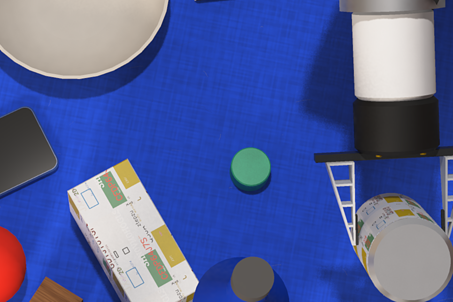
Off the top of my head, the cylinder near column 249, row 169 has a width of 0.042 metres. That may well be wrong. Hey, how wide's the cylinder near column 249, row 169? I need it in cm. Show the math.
Distance from the camera ~ 142.2 cm
Opposite edges: (231, 163), (268, 175)
Apparent span = sqrt((268 - 231)**2 + (175 - 163)**2) = 39 px
Focal length ~ 1560 px
Actual span = distance from the camera * apparent span / focal length = 142.2 * 39 / 1560 = 3.6 cm
